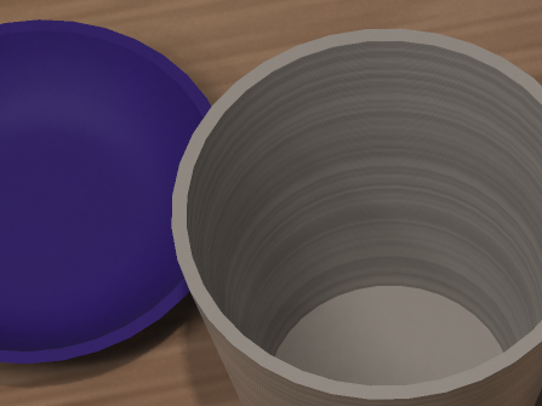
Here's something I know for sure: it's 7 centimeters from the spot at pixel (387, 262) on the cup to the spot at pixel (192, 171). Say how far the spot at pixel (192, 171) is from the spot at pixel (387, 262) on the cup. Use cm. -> 7 centimeters.
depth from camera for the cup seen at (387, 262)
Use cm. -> 66.3 centimeters.
